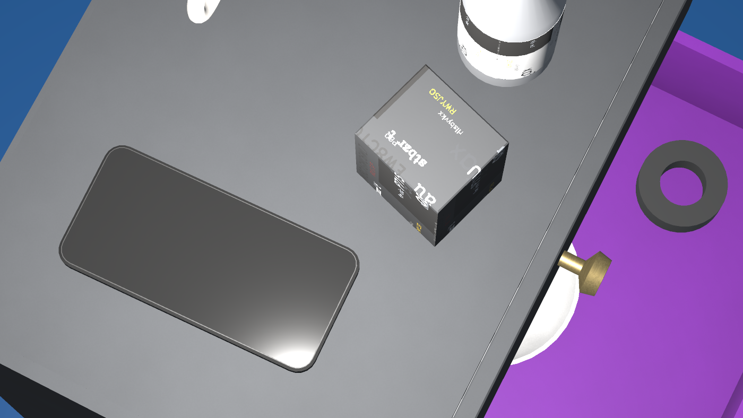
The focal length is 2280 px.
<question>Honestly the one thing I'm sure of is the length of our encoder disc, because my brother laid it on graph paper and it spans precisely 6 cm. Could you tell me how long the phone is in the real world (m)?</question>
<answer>0.16</answer>
